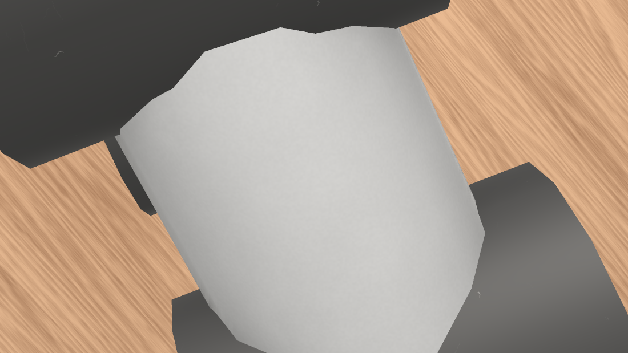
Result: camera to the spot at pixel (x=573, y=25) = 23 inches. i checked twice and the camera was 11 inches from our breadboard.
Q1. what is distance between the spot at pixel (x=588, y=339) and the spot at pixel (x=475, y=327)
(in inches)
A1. 1 inch

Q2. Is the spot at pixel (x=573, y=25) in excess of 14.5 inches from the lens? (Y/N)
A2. Y

